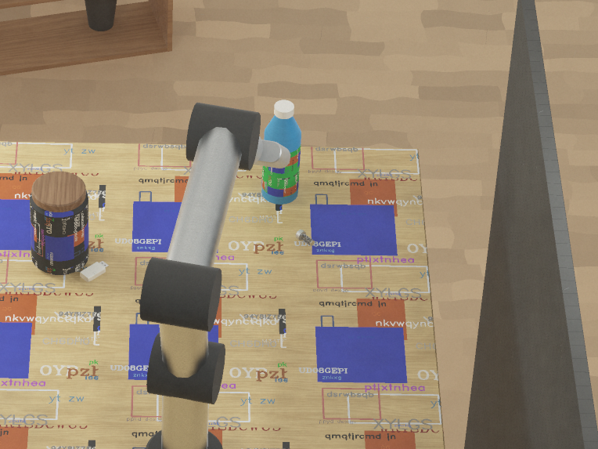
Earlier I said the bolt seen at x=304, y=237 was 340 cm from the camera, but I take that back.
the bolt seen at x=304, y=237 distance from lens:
420 cm
